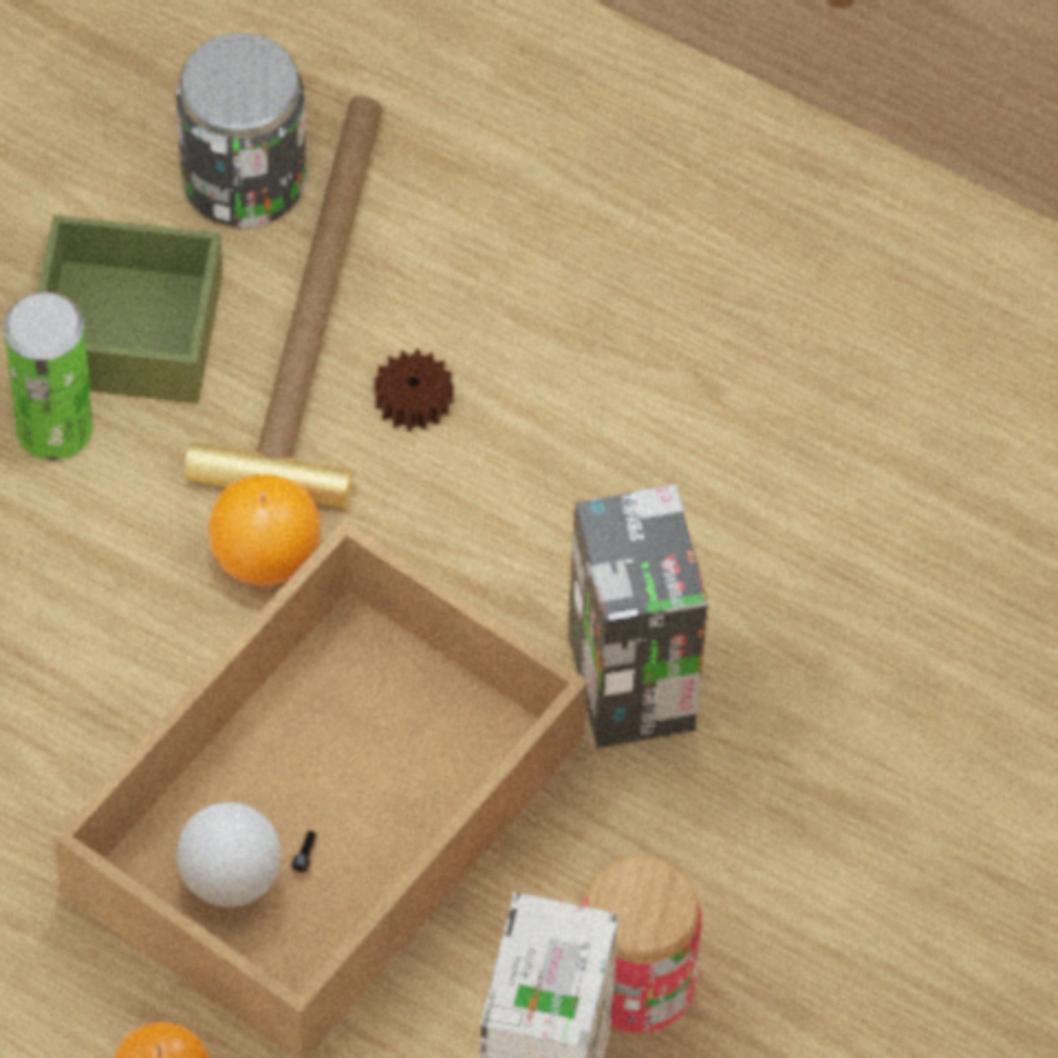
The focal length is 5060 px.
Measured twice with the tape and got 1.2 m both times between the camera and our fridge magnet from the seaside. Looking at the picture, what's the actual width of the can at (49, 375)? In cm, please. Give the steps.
Depth ≈ 337.7 cm
Edges: (8, 380), (87, 373)
Size in pixels = √((87 − 8)² + (380 − 373)²) = 79 px
Physical size = depth × size in pixels / focal length = 337.7 × 79 / 5060 = 5.3 cm
